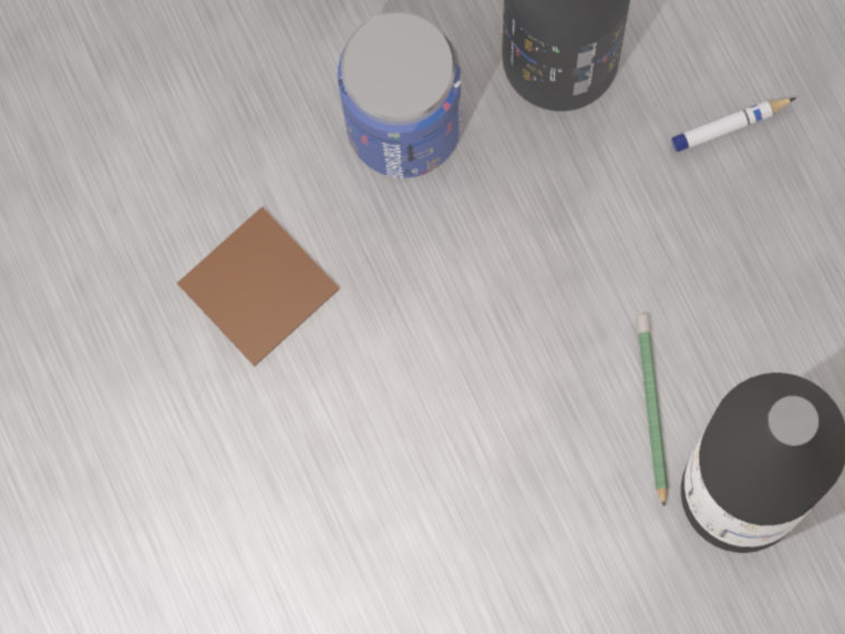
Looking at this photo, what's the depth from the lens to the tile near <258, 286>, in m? 1.88 m
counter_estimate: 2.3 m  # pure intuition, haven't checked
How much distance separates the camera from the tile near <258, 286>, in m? 1.88 m
